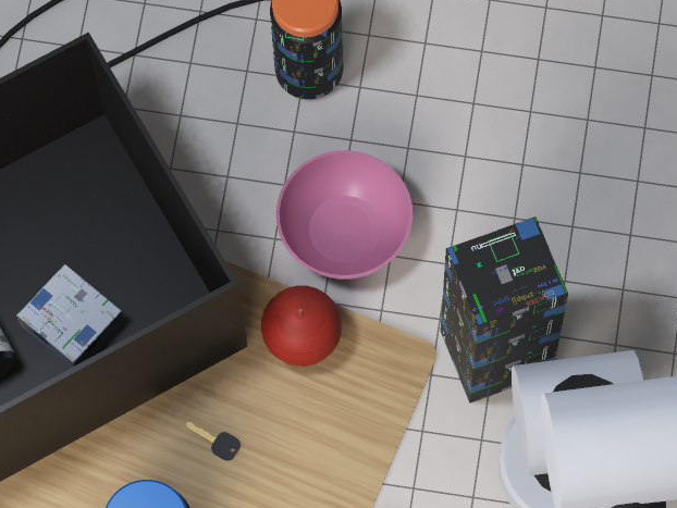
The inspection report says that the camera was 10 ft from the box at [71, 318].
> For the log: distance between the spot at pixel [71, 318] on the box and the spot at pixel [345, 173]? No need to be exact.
Around 1 ft.
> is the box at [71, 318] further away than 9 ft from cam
Yes.
